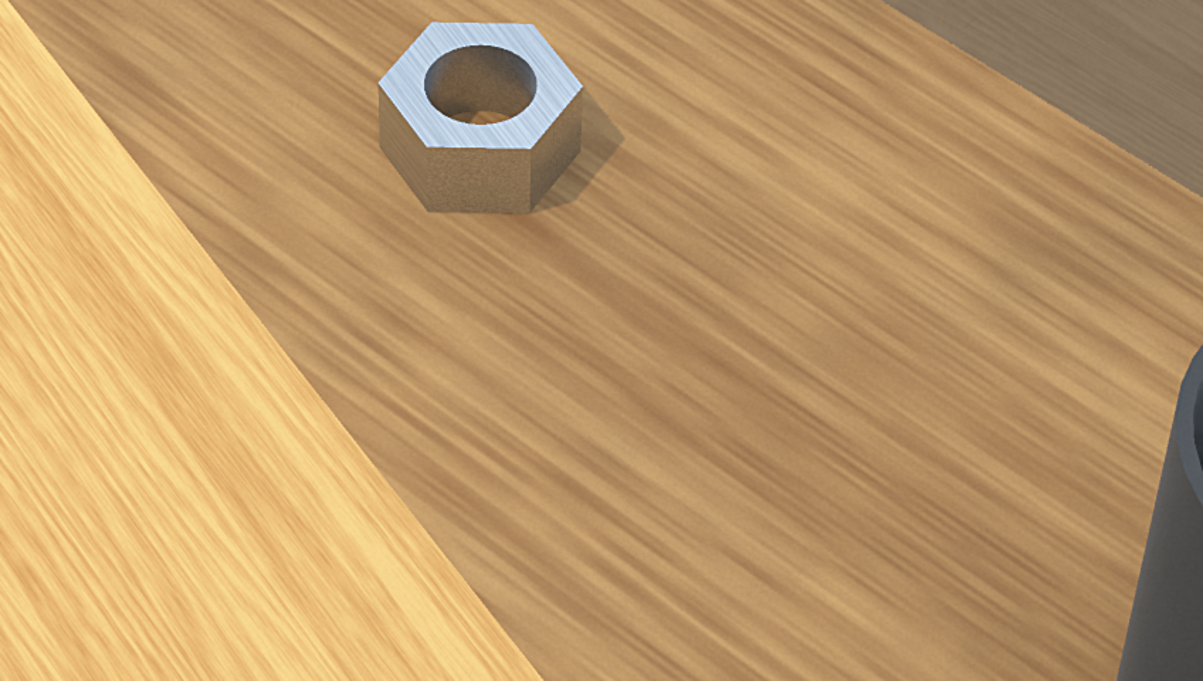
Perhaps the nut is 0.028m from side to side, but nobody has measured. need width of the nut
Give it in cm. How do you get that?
Depth ≈ 81.7 cm
Edge pixels: (379, 117), (580, 117)
Size in the image = 580 - 379 = 201 px
Focal length ≈ 3750 px
Real size = depth · size in the image / focal length = 81.7 · 201 / 3750 = 4.4 cm
